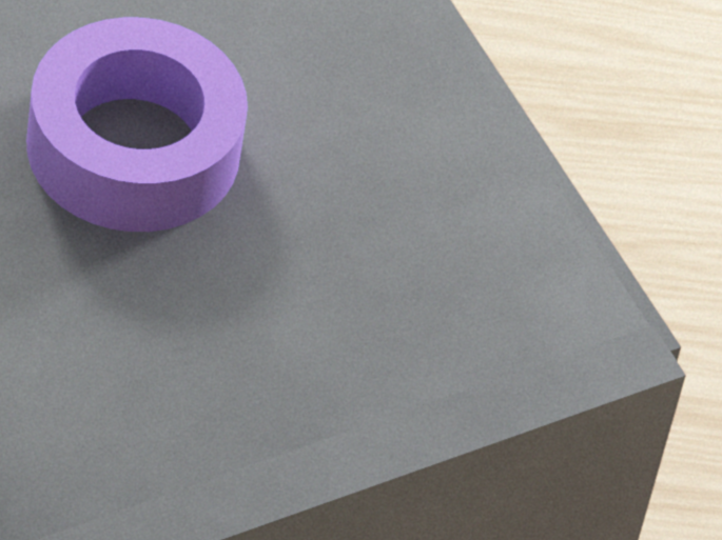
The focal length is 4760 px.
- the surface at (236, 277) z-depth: 115.5cm.
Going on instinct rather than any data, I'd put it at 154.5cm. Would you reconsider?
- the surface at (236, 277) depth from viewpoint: 115.5cm.
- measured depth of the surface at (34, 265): 115cm.
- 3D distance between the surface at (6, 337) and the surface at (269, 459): 7.1cm.
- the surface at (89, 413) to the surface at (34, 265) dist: 4.6cm.
